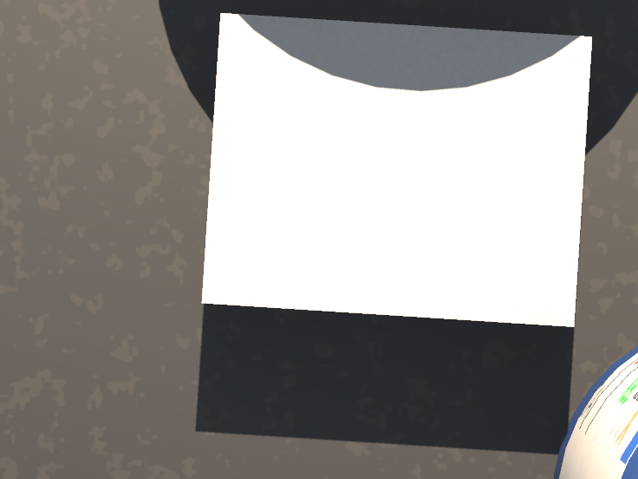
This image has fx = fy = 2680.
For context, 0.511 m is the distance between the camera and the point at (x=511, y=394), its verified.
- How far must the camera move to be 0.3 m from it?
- Going by the figure you gave, it's 0.211 m.
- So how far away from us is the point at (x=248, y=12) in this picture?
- The depth is 0.514 m.
